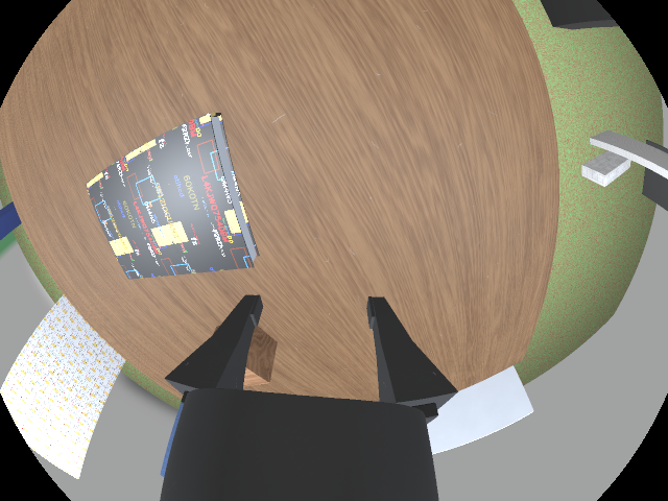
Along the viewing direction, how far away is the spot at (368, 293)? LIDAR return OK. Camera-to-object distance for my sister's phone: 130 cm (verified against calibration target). approx. 20.8 cm
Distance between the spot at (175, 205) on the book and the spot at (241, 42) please approx. 12.8 cm
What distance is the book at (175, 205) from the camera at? approx. 14 cm
